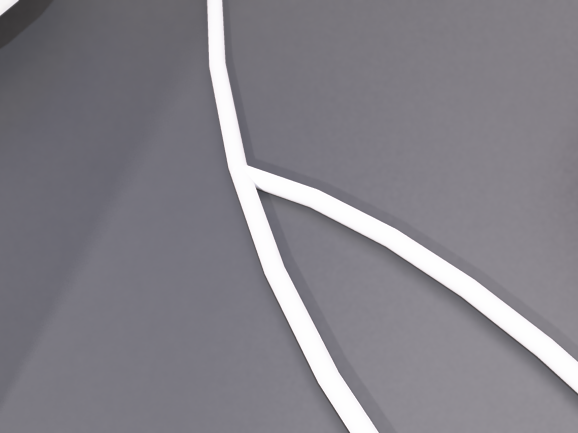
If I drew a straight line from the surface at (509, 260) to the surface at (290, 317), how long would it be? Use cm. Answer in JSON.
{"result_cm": 6}
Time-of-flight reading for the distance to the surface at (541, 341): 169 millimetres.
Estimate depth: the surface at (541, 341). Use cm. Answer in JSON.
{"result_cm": 16.9}
